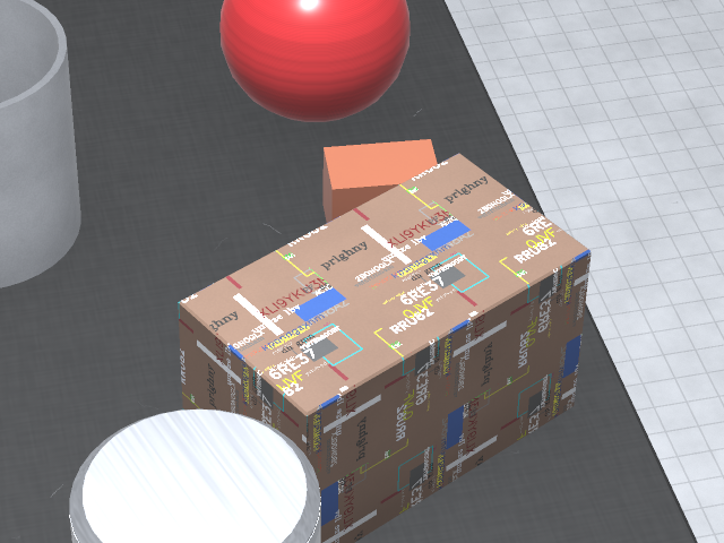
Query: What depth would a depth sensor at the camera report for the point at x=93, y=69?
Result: 1011 millimeters
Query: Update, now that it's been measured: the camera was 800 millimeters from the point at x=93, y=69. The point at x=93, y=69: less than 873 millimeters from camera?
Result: Yes
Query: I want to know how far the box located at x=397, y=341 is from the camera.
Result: 613 millimeters
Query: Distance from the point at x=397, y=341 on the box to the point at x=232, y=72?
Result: 183 millimeters
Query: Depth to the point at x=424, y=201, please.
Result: 655 millimeters
